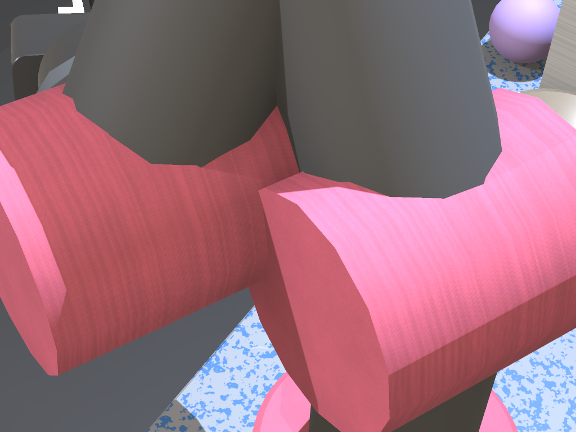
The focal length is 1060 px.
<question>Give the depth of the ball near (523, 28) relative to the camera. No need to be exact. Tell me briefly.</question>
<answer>Approximately 30 inches.</answer>
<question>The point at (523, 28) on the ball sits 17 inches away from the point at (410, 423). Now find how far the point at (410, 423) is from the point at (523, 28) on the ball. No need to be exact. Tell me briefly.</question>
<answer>I get 17 inches.</answer>
